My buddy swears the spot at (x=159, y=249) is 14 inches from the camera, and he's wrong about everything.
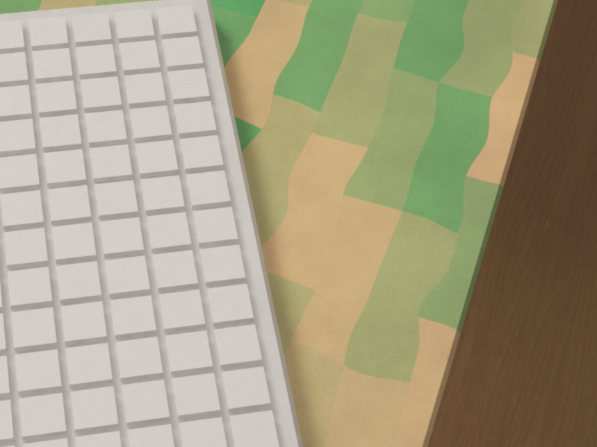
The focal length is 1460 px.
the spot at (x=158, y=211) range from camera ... 23.5 inches
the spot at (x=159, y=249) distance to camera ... 23.1 inches
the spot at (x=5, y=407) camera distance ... 21.3 inches
